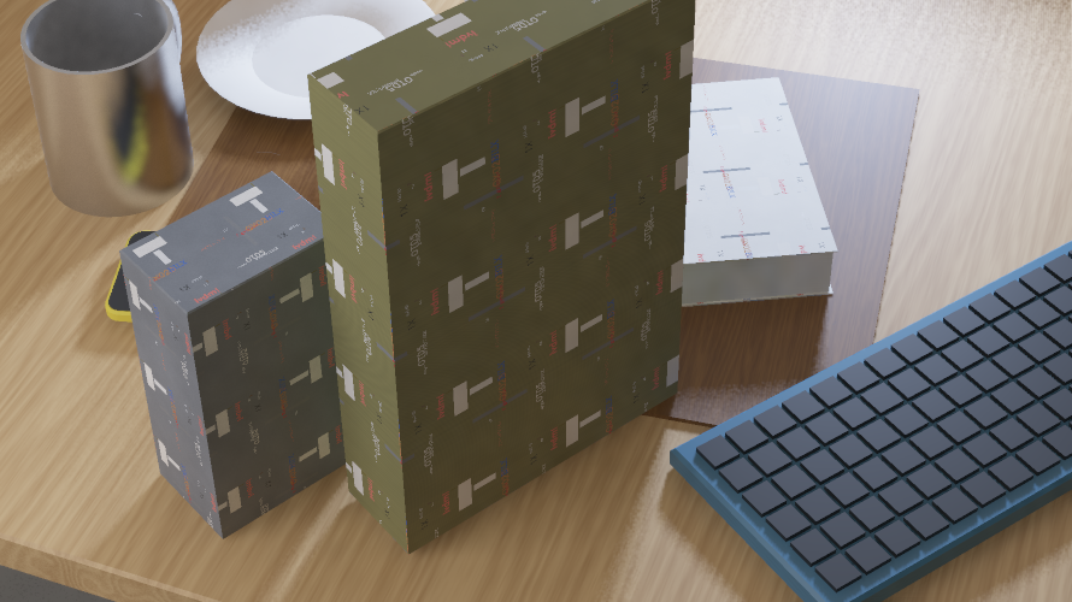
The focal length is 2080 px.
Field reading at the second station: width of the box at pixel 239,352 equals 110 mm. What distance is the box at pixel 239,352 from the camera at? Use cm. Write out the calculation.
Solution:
True size ≈ 11.0 cm (your figure)
Opposite edges: (143, 374), (332, 339)
Apparent size = √((332 - 143)² + (374 - 339)²) = 192 px
Distance = focal length · true size / apparent size = 2080 · 11.0 / 192 = 119.2 cm
